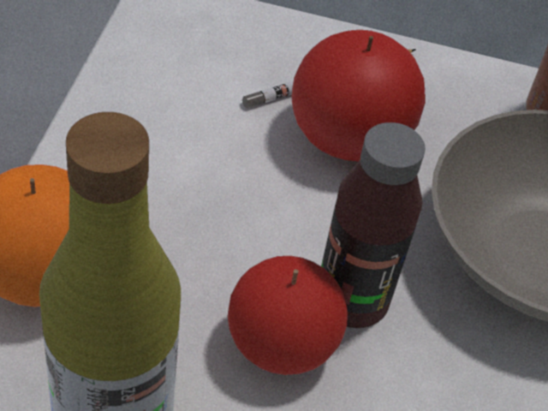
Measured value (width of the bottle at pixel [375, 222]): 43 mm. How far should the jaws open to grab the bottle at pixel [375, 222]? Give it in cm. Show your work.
Actual size ≈ 4.3 cm (from the question)
No estimate is needed, so the answer is 4.3 cm.
